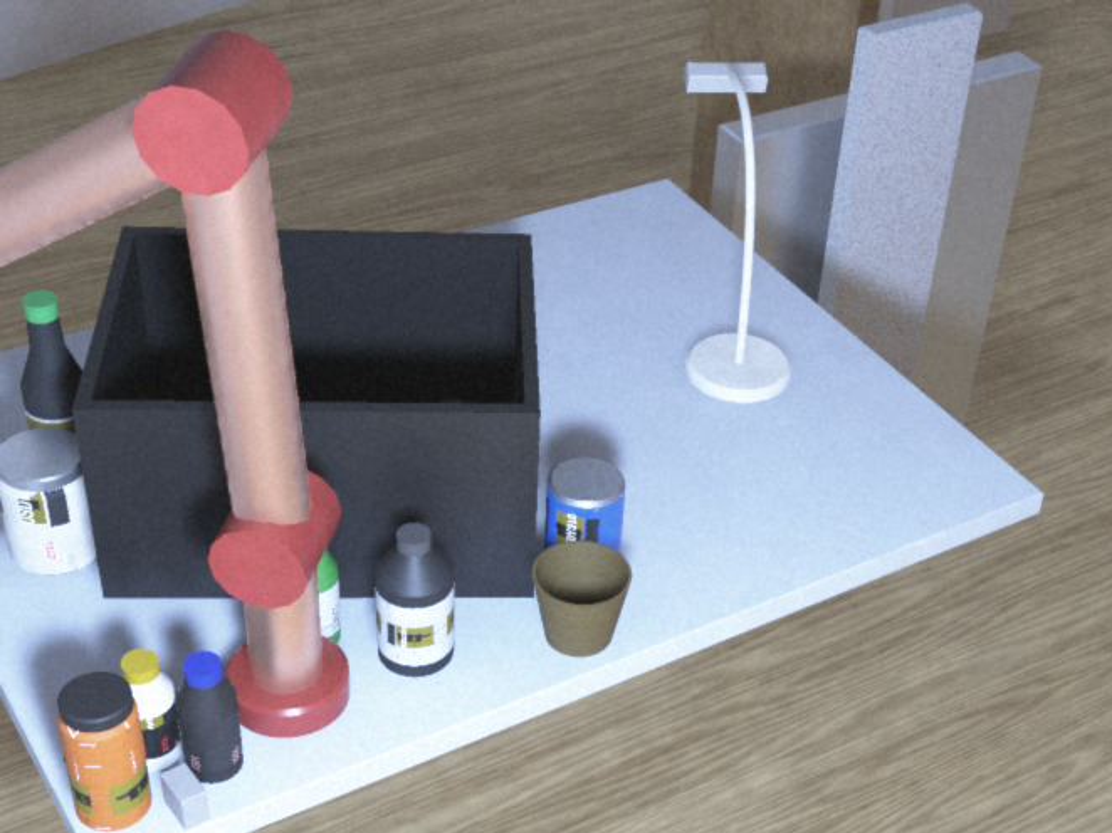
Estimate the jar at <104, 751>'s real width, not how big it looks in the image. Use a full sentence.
The physical width of the jar at <104, 751> comes out to 0.06 metres.
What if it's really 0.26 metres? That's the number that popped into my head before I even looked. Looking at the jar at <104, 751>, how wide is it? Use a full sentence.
In reality, the jar at <104, 751> is 0.06 metres wide.
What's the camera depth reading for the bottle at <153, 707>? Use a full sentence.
The depth of the bottle at <153, 707> is 1.51 metres.
